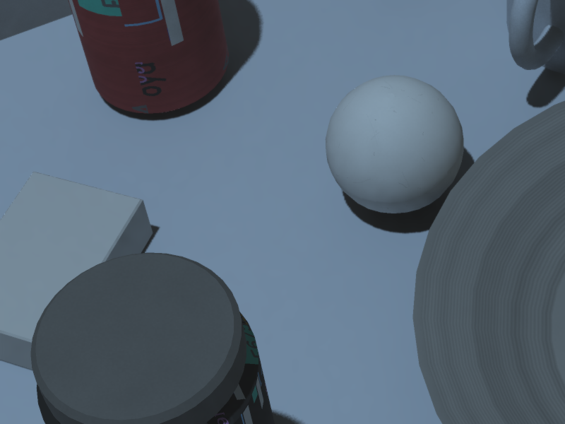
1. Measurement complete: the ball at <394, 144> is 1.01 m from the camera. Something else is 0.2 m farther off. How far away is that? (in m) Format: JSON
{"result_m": 1.21}
